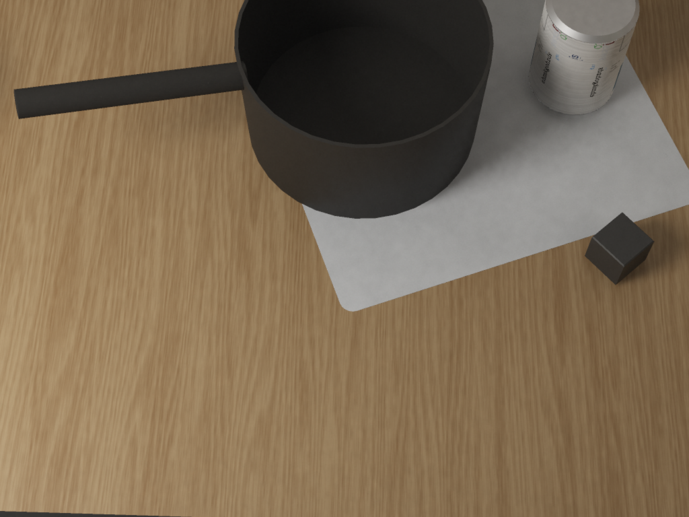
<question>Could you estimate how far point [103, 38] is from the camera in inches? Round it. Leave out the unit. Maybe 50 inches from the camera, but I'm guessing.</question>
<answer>43</answer>
